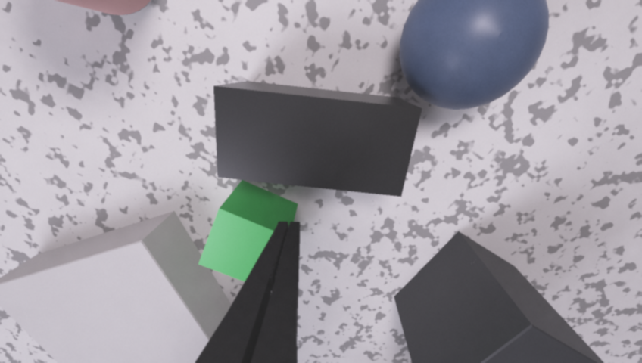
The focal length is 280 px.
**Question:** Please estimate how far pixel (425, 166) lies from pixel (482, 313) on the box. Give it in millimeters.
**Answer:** 101 millimetres

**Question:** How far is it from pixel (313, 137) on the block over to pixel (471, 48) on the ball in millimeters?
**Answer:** 79 millimetres

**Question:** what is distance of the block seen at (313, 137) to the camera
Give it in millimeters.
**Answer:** 141 millimetres

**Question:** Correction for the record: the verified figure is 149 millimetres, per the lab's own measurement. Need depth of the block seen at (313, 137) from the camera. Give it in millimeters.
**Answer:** 149 millimetres

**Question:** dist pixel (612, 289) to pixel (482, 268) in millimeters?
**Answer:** 171 millimetres

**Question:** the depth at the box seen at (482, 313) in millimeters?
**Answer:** 178 millimetres

